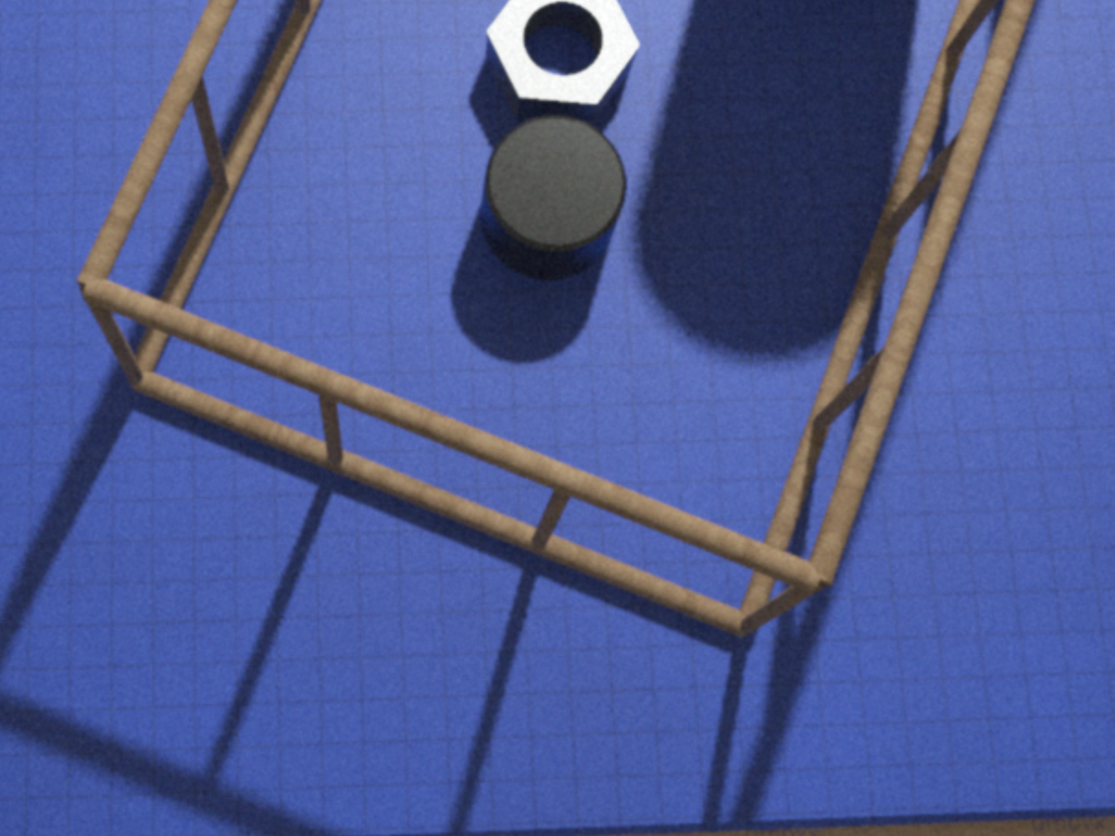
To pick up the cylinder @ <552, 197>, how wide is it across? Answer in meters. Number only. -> 0.032
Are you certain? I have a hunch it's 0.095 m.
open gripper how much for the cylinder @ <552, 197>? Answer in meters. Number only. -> 0.032
